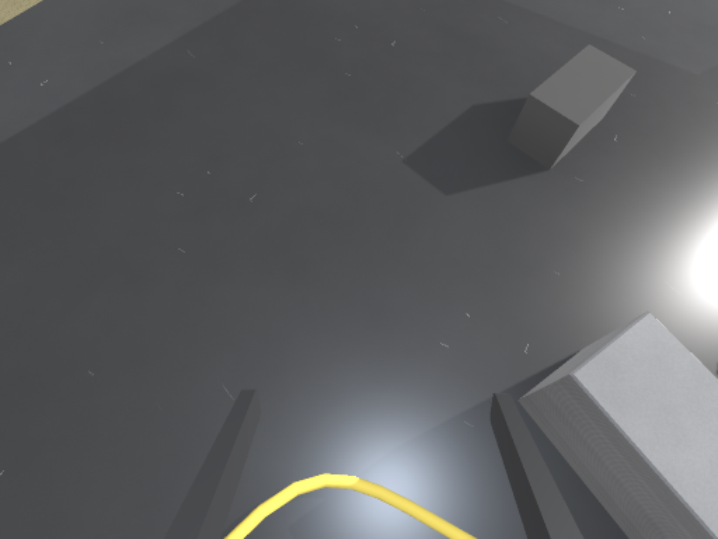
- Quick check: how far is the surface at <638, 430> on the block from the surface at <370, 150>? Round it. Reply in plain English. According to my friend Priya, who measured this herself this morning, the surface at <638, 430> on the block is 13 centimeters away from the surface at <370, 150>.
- From the surface at <638, 430> on the block to the surface at <370, 150> it is 13 centimeters.
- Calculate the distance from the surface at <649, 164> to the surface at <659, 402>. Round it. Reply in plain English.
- A string stretched from the surface at <649, 164> to the surface at <659, 402> would measure 12 centimeters.
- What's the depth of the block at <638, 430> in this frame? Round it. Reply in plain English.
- The camera is separated from the block at <638, 430> by 10 centimeters.
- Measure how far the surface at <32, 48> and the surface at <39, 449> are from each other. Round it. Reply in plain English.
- Measured point to point, the surface at <32, 48> and the surface at <39, 449> are 18 centimeters apart.
